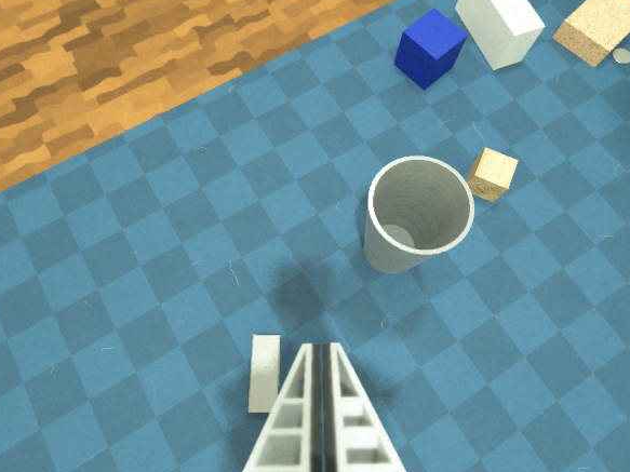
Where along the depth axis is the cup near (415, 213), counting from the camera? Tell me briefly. 34.6 centimeters from the camera.
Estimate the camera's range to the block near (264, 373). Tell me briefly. 33.1 centimeters, roughly.
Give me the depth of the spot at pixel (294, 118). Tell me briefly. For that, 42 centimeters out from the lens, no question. From what you told me, 42 centimeters.
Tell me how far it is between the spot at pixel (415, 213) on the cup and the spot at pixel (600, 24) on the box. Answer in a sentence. I get 32 centimeters.
